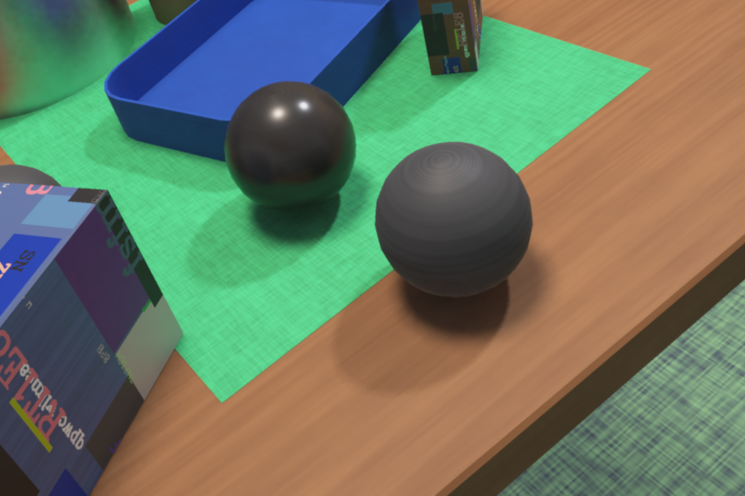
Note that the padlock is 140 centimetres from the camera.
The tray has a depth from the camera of 57.8 centimetres.
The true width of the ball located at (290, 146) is 6.6 centimetres.
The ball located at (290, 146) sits 38.1 centimetres from the camera.
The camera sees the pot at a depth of 55.1 centimetres.
